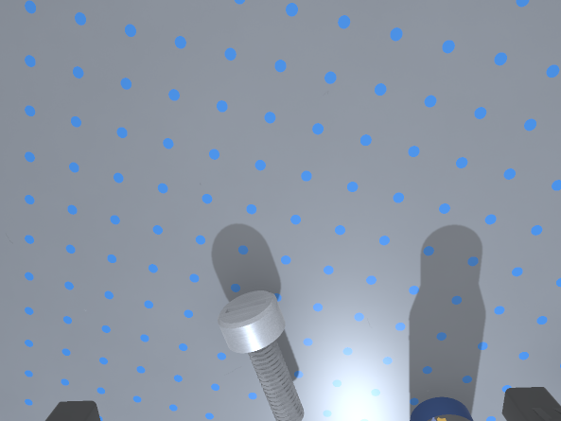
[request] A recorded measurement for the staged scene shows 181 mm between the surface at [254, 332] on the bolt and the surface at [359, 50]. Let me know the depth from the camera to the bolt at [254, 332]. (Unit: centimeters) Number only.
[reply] 23
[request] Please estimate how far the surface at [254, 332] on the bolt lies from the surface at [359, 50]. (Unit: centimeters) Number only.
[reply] 18.1
